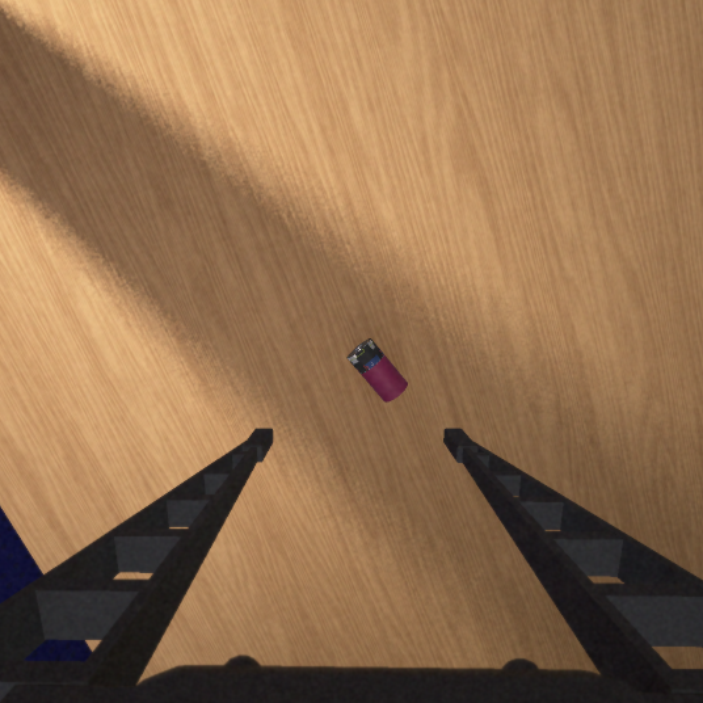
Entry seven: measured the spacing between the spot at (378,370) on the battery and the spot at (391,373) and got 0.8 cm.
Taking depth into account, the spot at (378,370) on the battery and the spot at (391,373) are 0.8 cm apart.
